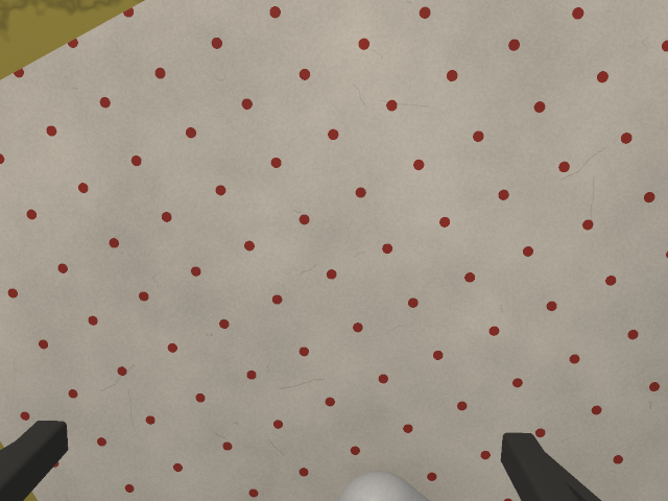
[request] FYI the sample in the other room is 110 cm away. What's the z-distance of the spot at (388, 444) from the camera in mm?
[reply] Roughly 184 mm.
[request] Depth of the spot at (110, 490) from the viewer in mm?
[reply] Roughly 192 mm.
